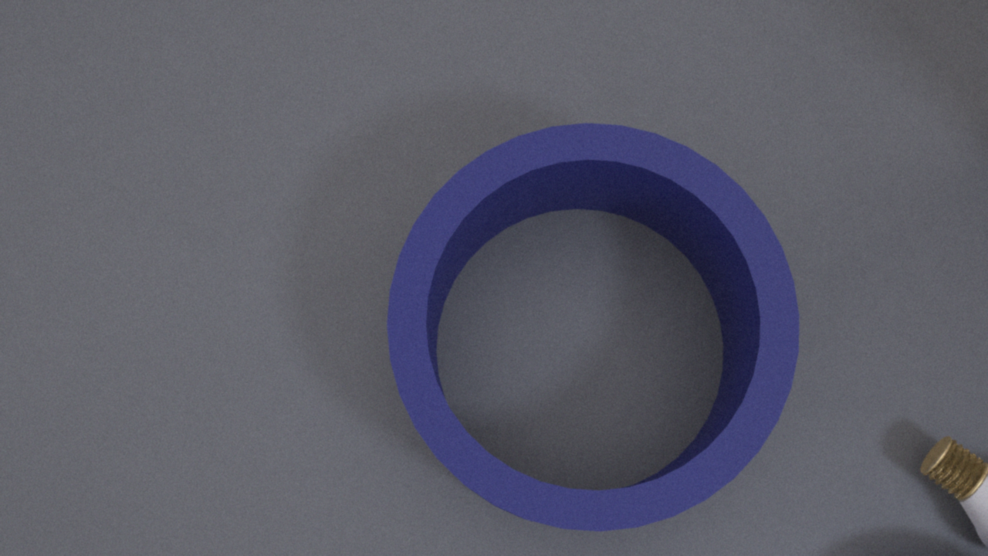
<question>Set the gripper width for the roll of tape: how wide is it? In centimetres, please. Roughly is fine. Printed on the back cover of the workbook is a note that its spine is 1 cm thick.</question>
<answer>approx. 9 cm</answer>
